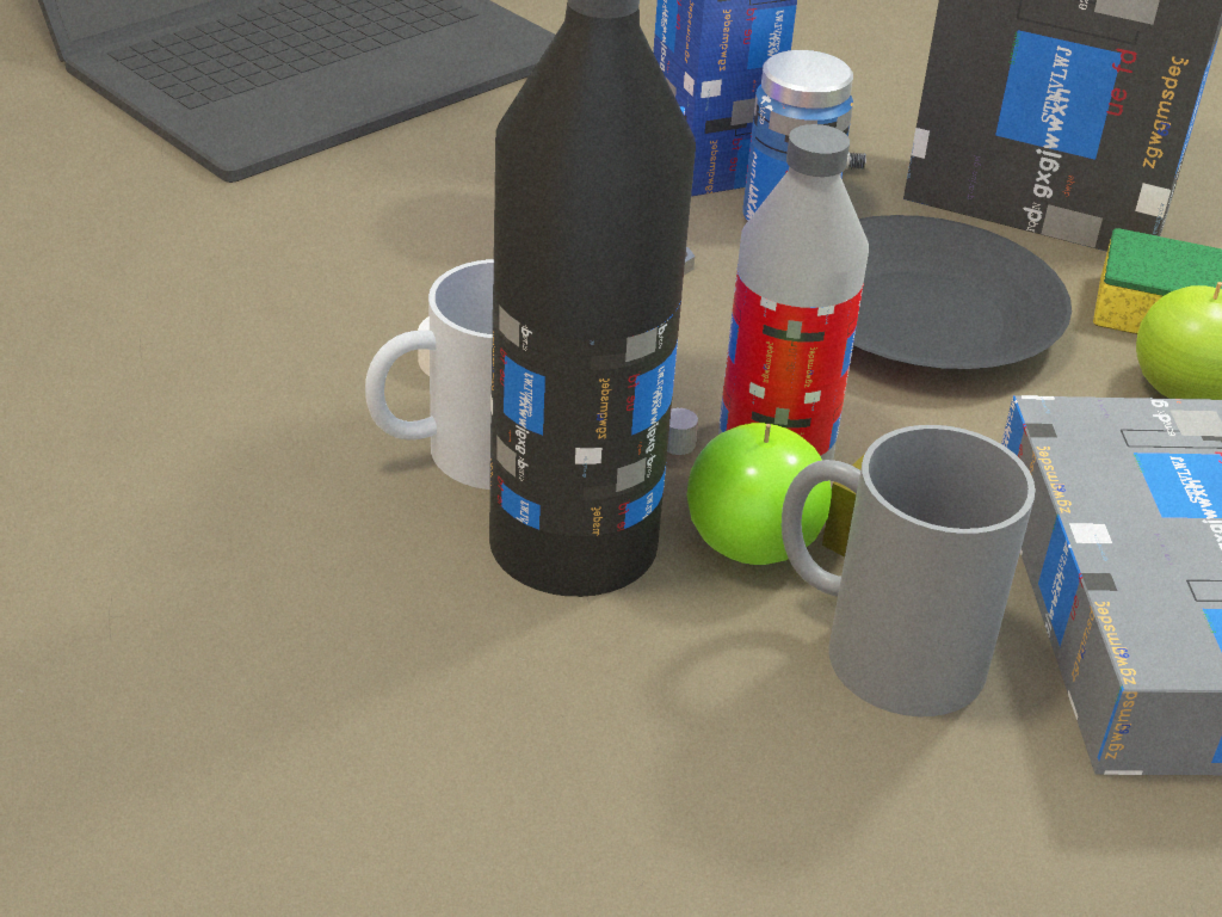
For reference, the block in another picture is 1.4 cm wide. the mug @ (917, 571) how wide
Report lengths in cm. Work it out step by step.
Distance: about 82.1 cm
Edge pixels: (781, 532), (1009, 592)
Span in pixels = sqrt((1009 - 781)^2 + (592 - 532)^2) = 236 px
Focal length: about 1760 px
Physical span = distance * span in pixels / focal length = 82.1 * 236 / 1760 = 11.0 cm
